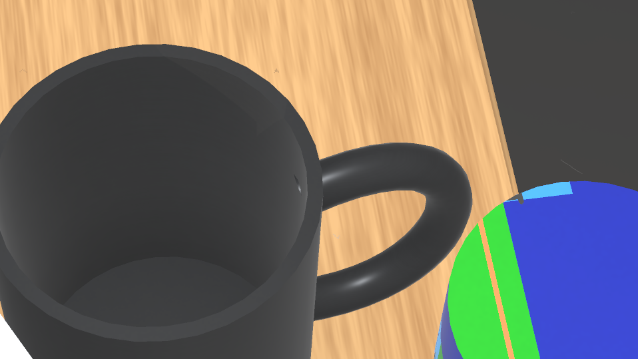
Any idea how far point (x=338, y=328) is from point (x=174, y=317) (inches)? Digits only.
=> 1.5
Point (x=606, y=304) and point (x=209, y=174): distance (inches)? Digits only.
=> 8.9
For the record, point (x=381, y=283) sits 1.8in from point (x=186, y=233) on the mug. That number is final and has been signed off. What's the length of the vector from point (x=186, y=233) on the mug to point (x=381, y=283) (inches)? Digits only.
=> 1.8
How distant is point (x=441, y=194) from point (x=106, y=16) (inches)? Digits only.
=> 4.9
